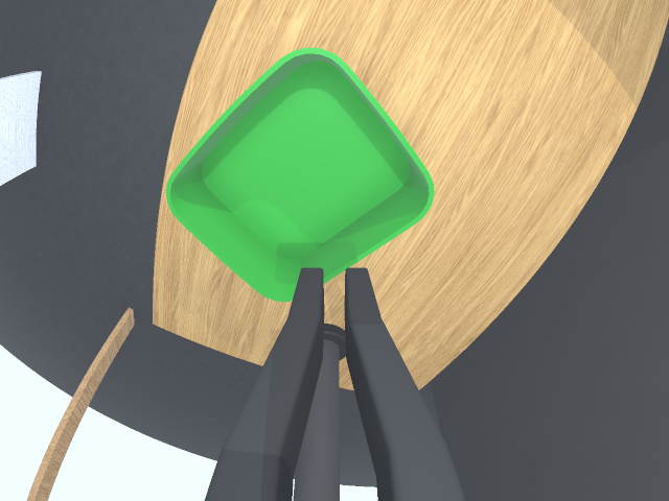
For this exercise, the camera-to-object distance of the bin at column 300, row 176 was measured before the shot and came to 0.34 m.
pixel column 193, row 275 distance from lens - 0.425 m
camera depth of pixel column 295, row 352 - 0.075 m
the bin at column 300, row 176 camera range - 0.34 m
